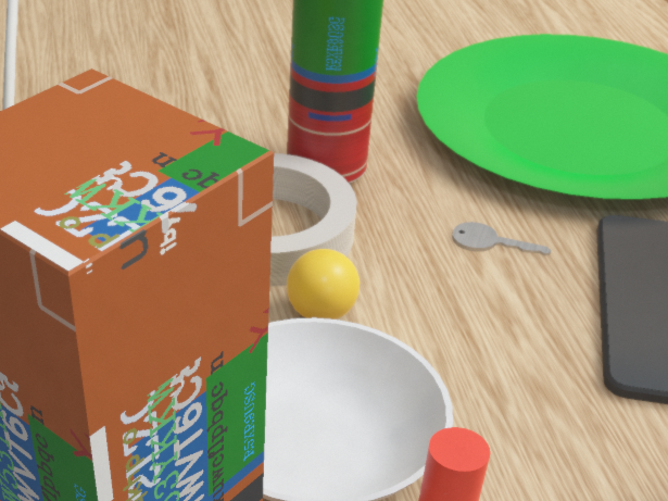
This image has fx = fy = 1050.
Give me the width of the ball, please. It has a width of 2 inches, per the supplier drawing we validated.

2 inches

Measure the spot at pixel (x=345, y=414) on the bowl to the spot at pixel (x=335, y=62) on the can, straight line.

about 11.8 inches

